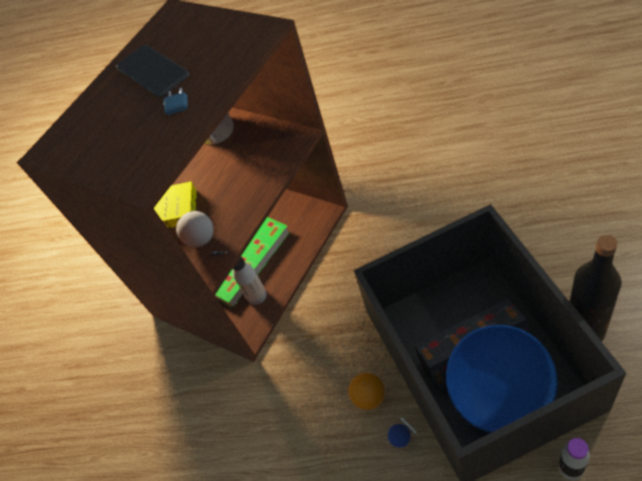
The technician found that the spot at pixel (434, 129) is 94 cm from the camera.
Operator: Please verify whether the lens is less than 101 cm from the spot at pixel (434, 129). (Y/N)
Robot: Y
